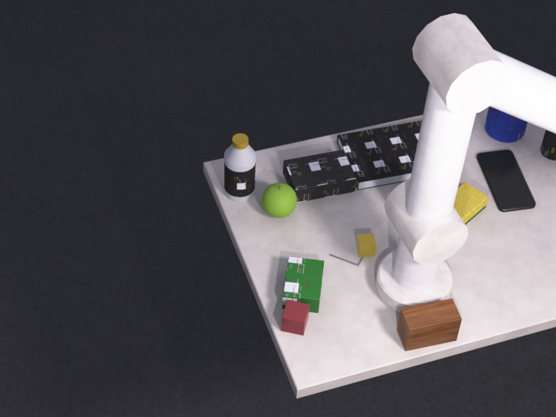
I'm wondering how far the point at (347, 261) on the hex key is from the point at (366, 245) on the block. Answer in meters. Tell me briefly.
Somewhere around 0.05 metres.

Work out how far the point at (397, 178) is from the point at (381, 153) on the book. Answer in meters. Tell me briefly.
approx 0.07 metres

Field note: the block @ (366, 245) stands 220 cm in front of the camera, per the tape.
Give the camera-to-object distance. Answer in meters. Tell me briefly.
Depth: 2.2 metres.

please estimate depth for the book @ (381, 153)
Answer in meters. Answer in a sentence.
That's 2.37 metres.

